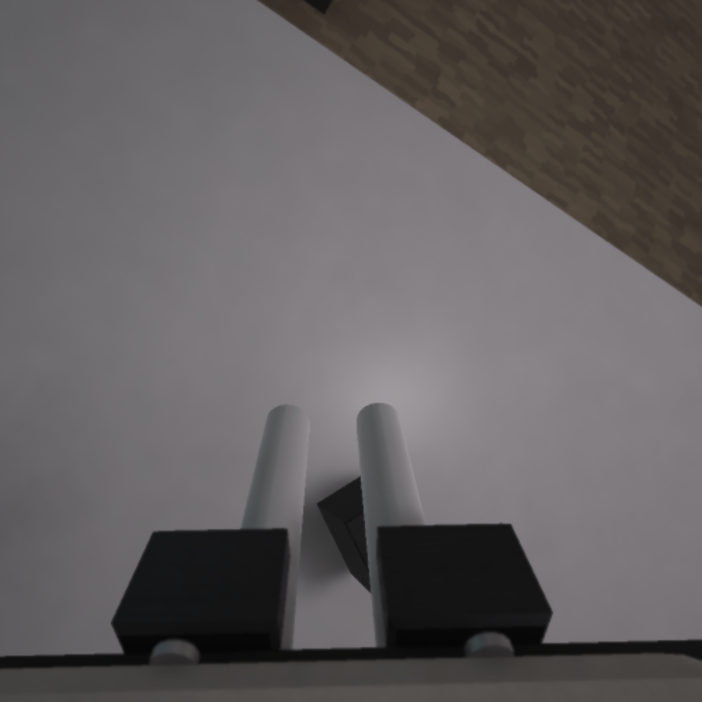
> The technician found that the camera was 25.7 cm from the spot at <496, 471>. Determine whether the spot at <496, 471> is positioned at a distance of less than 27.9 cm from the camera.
Yes.
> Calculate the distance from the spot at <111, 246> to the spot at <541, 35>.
Going straight from the spot at <111, 246> to the spot at <541, 35> covers 145.3 cm.
